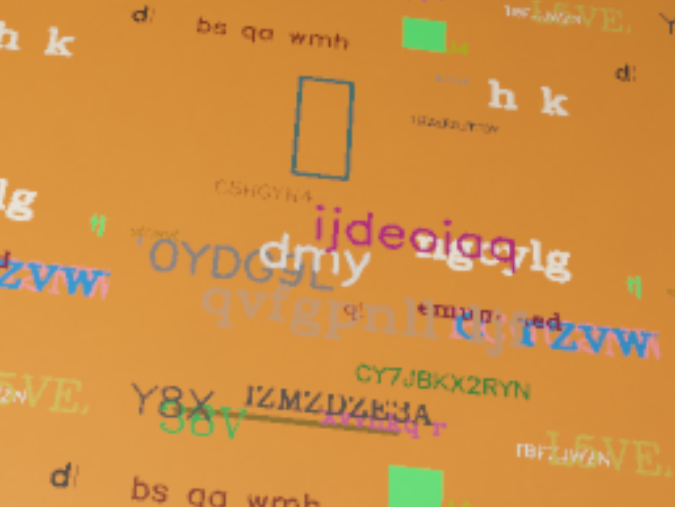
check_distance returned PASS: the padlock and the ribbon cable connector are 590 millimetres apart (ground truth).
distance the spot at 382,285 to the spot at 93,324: 112 millimetres
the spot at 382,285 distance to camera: 422 millimetres
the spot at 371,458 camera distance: 382 millimetres
